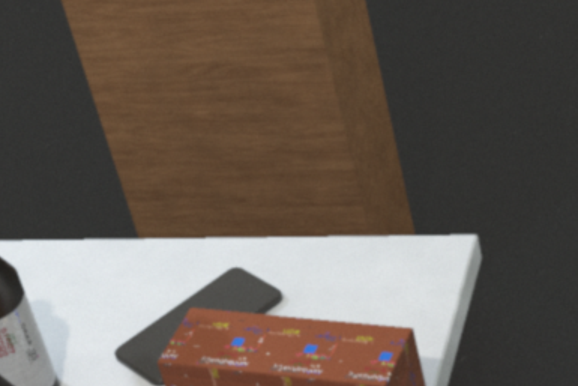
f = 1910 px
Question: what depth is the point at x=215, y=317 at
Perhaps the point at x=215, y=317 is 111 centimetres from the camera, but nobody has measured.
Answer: 159 centimetres

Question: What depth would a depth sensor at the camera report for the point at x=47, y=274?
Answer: 181 centimetres

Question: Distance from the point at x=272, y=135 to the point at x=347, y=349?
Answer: 131 centimetres

